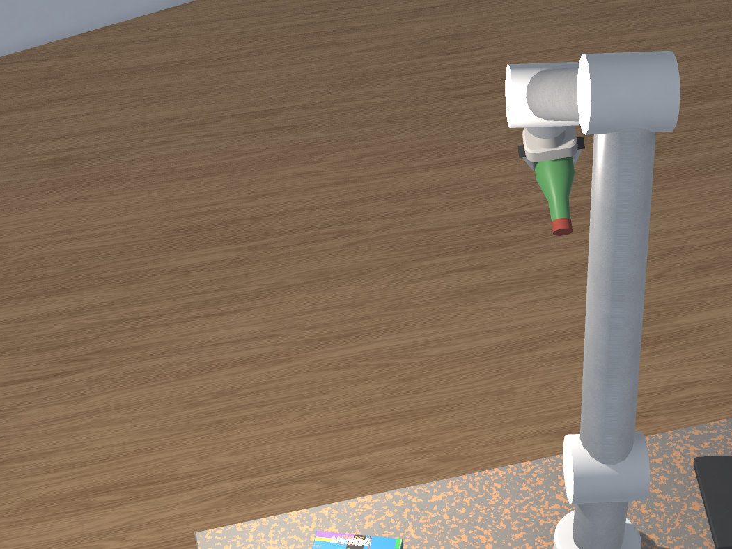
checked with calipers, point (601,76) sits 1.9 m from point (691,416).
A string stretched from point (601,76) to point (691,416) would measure 1.9 m.
